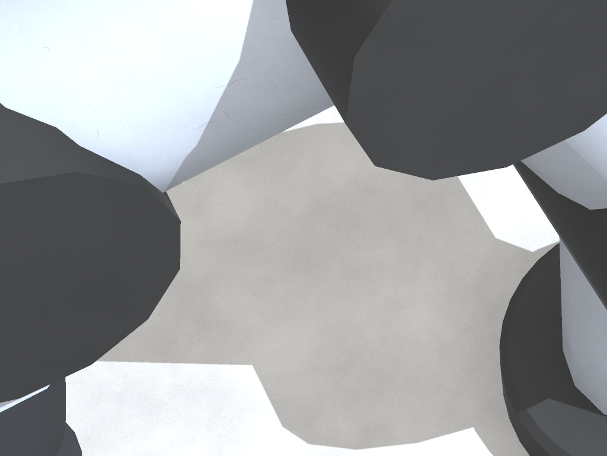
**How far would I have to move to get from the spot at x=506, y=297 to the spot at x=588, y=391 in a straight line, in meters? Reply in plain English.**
The vector from the spot at x=506, y=297 to the spot at x=588, y=391 has a length of 0.086 m.

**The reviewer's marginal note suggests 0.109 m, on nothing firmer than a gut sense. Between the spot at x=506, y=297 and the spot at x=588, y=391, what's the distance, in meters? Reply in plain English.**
Taking depth into account, the spot at x=506, y=297 and the spot at x=588, y=391 are 0.086 m apart.

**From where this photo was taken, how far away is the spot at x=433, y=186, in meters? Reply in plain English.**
Seen from the camera, the spot at x=433, y=186 lies at a depth of 0.786 m.

